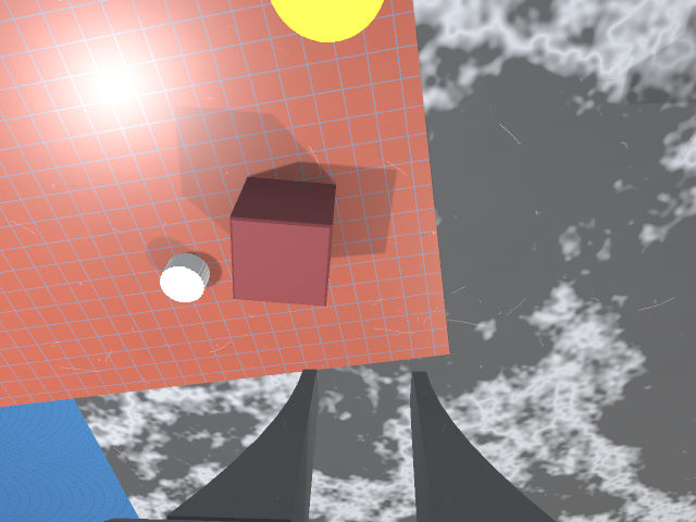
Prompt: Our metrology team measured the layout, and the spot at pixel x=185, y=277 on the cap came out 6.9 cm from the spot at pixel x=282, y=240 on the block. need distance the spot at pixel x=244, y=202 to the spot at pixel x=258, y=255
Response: Straight line: 2.2 cm.

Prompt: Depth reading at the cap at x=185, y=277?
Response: The camera is 25.3 cm from the cap at x=185, y=277.

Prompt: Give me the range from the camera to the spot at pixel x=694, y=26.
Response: Depth: 20.1 cm.

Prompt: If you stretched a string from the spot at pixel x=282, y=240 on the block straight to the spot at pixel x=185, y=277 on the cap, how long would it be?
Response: I get 6.9 cm.

